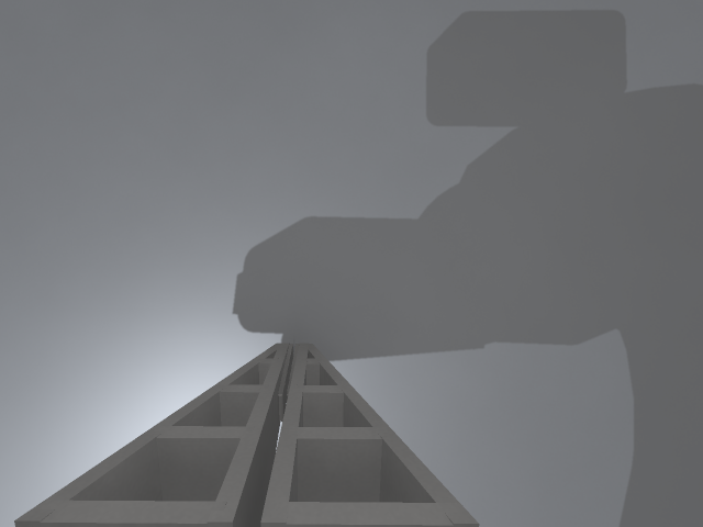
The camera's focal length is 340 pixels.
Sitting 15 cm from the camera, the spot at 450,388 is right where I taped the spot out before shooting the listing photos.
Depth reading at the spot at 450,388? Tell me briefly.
Using the given value, 15 cm.
